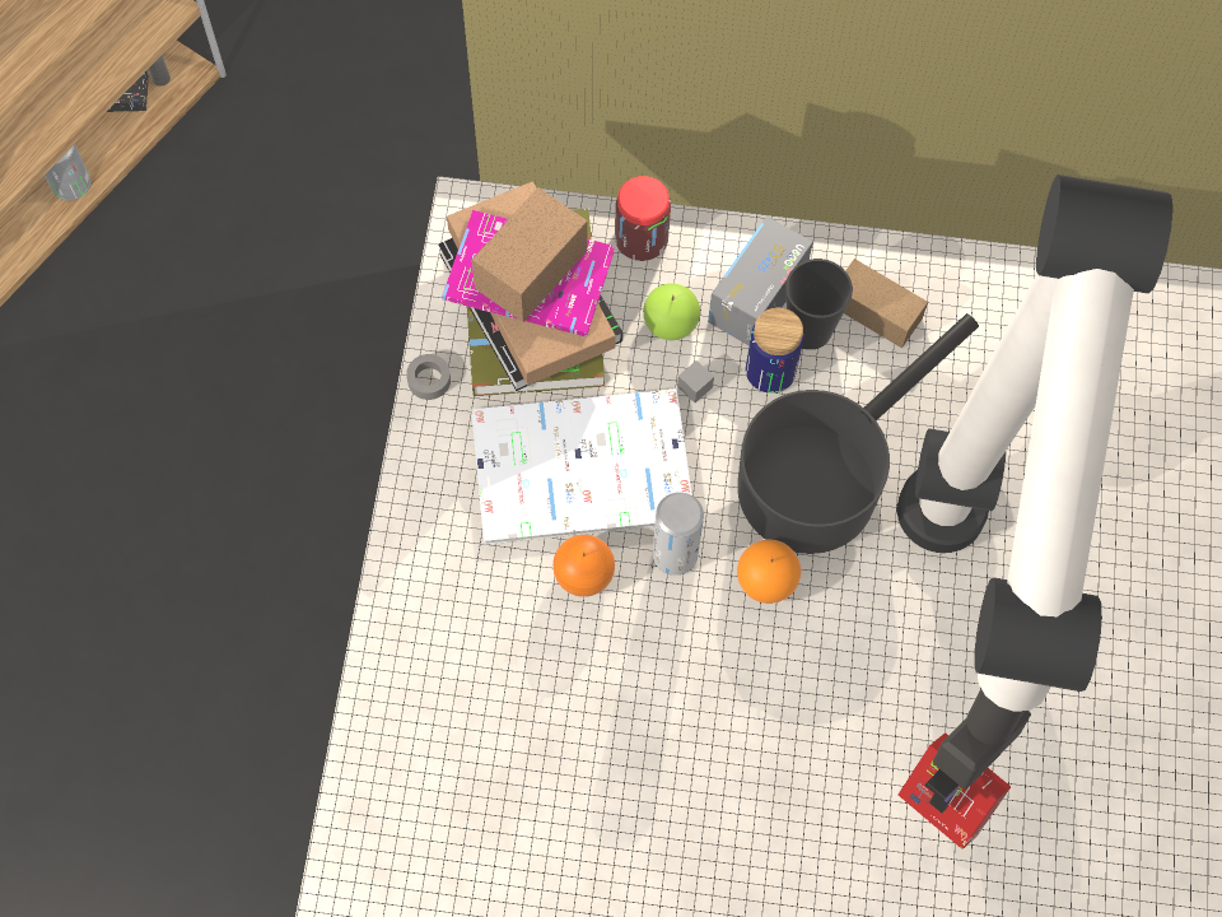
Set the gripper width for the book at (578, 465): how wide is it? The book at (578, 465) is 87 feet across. About 0.6 feet, going by the photo. Is 87 feet a typo?
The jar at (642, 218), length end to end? 0.4 feet
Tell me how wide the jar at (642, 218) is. 0.2 feet
